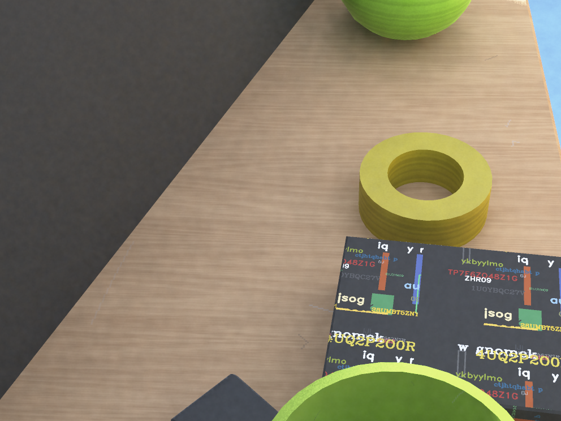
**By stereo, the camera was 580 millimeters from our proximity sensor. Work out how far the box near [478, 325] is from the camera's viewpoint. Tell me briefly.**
The camera depth at the box near [478, 325] is 335 millimeters.

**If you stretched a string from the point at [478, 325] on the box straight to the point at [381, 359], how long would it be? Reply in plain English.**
Straight-line distance, the point at [478, 325] on the box to the point at [381, 359]: 37 millimeters.

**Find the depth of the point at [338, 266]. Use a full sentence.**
The distance from the camera to the point at [338, 266] is 395 millimeters.

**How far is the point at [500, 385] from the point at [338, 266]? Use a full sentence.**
The direct distance between the point at [500, 385] and the point at [338, 266] works out to 99 millimeters.

